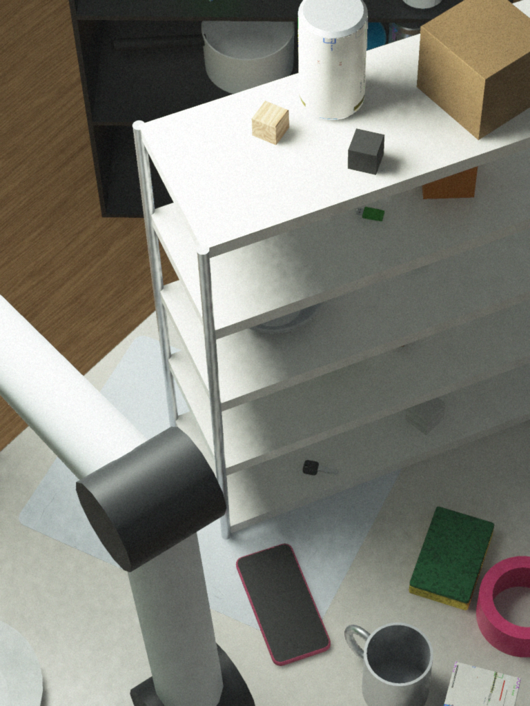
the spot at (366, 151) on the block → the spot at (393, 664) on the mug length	0.6 metres
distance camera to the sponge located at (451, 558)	2.1 metres
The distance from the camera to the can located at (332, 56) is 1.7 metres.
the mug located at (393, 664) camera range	2 metres
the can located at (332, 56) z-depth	1.7 metres
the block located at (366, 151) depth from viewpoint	1.7 metres
